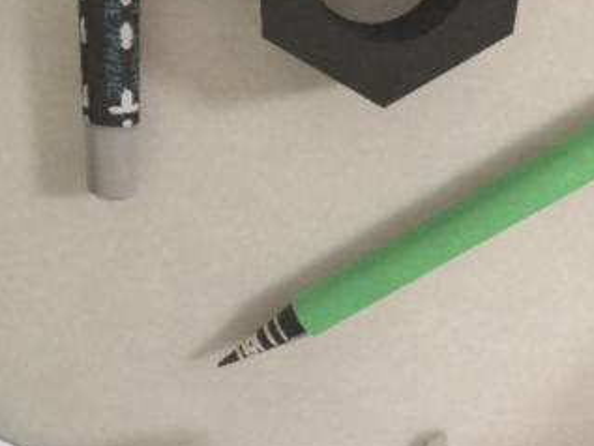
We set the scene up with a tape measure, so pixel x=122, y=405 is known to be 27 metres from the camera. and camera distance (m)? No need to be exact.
It looks closer to 0.16 metres, so I'd double-check that 27 metres.
